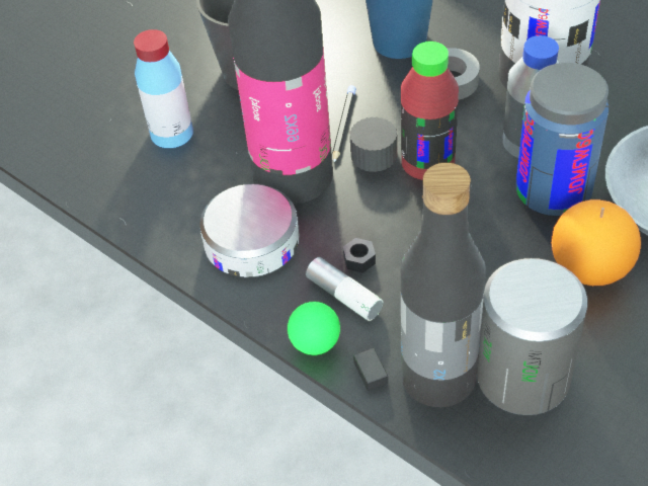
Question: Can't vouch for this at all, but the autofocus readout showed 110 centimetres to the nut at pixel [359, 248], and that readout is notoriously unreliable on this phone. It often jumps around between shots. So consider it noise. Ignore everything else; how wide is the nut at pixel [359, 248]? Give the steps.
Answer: Depth ≈ 94.2 cm
Edge pixels: (343, 255), (375, 255)
Apparent size = 375 - 343 = 32 px
Focal length ≈ 1090 px
Real size = depth * apparent size / focal length = 94.2 * 32 / 1090 = 2.8 cm
